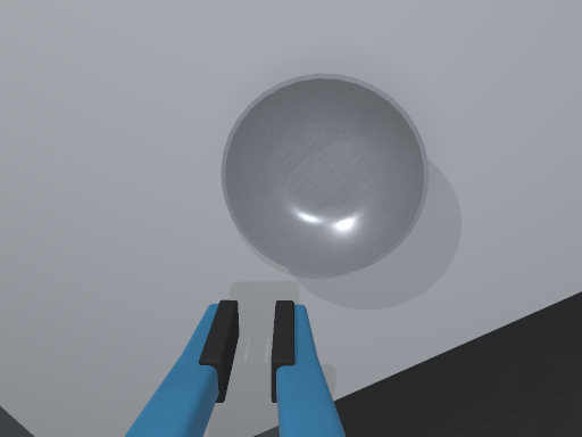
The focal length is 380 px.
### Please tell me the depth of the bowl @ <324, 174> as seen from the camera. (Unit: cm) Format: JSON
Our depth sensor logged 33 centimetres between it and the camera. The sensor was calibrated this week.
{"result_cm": 33}

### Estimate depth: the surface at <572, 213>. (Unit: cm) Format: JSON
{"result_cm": 31.5}

